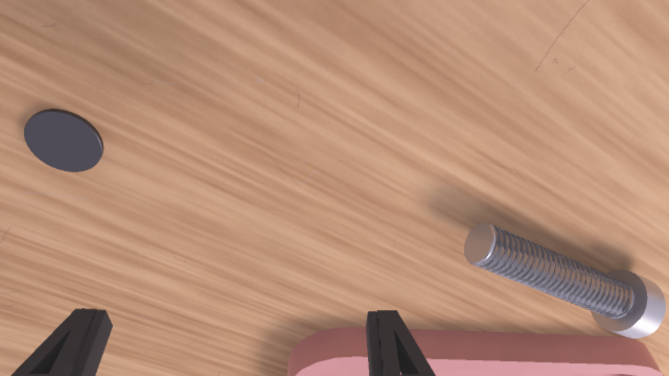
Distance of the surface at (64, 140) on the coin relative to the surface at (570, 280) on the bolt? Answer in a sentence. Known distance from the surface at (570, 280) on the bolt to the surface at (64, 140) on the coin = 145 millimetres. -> The vector from the surface at (570, 280) on the bolt to the surface at (64, 140) on the coin has a length of 145 millimetres.
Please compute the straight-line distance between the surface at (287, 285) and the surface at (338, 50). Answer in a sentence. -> The Euclidean distance from the surface at (287, 285) to the surface at (338, 50) measures 85 millimetres.
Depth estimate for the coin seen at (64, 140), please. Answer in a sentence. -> The range from the camera to the coin seen at (64, 140) is 127 millimetres.
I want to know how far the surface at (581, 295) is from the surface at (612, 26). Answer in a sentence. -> The straight-line distance between the surface at (581, 295) and the surface at (612, 26) is 79 millimetres.
